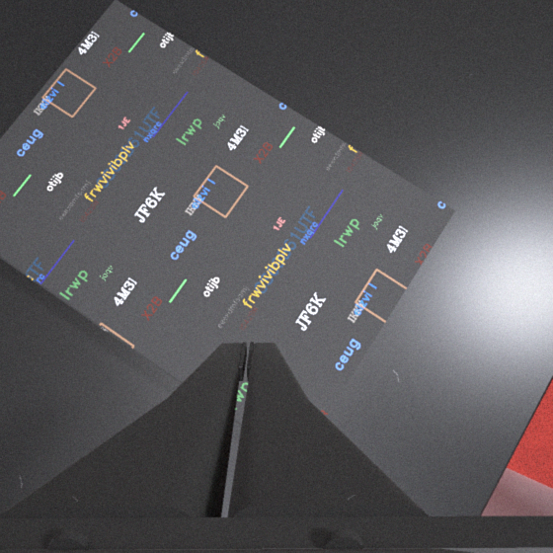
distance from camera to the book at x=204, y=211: 258 mm
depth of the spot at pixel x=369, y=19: 298 mm
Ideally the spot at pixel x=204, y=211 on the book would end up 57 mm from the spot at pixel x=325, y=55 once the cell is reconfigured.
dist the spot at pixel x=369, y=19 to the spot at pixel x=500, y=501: 593 mm
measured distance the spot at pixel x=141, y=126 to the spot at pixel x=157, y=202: 45 mm
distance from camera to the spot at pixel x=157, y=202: 258 mm
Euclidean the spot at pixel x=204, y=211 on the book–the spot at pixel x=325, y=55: 125 mm
